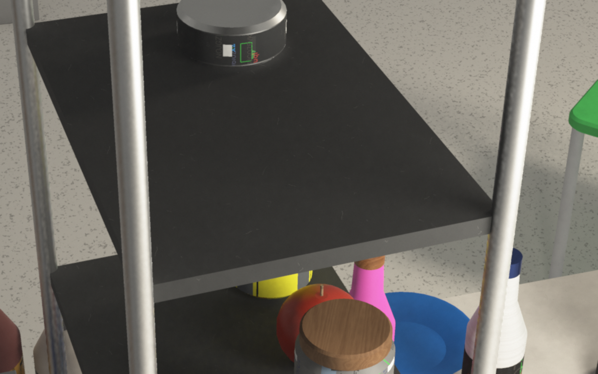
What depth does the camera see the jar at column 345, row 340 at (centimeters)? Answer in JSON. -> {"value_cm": 97.6}
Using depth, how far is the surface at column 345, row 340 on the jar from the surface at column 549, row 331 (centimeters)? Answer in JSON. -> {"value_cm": 65.8}
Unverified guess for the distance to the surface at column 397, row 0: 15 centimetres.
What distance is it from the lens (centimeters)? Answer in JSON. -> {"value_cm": 435.1}
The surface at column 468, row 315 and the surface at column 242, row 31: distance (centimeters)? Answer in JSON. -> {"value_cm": 67.7}
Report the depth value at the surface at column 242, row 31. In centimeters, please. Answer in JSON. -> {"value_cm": 102.6}
